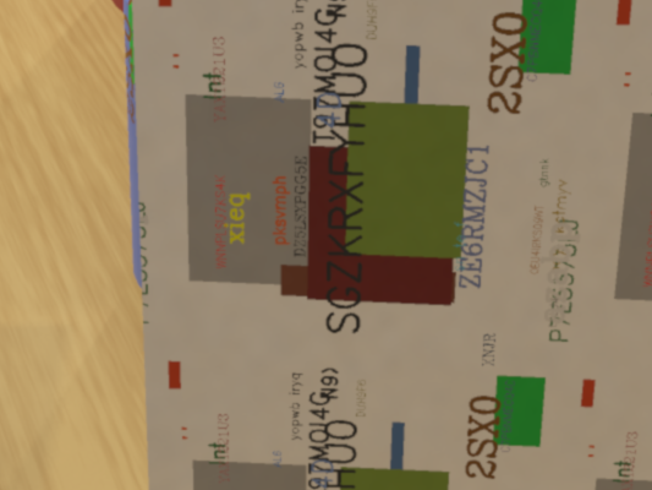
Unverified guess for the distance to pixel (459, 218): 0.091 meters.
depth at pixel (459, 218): 0.317 meters
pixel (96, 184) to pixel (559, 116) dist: 0.267 meters
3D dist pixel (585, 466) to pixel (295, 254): 0.063 meters
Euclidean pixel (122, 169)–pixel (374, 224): 0.253 meters
